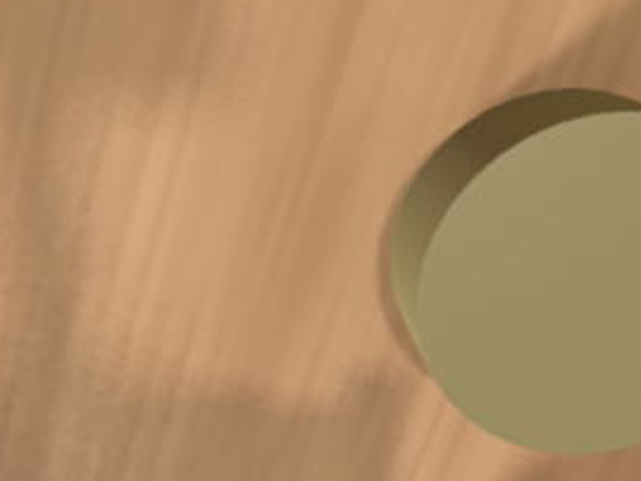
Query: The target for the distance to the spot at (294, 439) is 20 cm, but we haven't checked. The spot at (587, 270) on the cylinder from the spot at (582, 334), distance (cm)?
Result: 1.1 centimetres
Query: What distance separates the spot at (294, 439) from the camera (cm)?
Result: 19.4 centimetres
